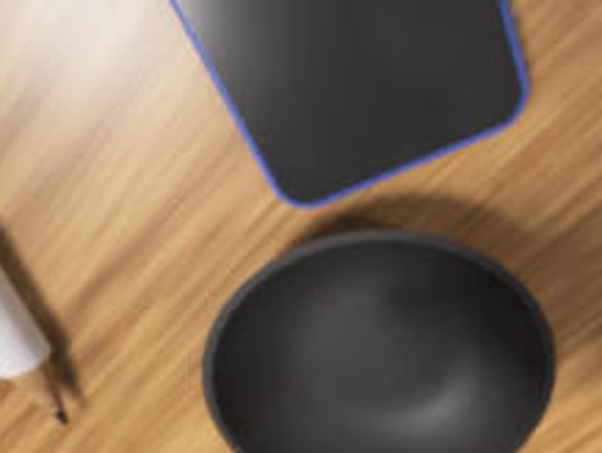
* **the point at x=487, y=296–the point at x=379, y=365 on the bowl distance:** 4.6 cm
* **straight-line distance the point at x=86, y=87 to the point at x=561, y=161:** 13 cm
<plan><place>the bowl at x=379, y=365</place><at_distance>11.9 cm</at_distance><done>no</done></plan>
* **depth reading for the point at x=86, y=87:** 16.6 cm
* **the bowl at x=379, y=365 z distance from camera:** 18.9 cm
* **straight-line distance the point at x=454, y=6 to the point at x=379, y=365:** 11.1 cm
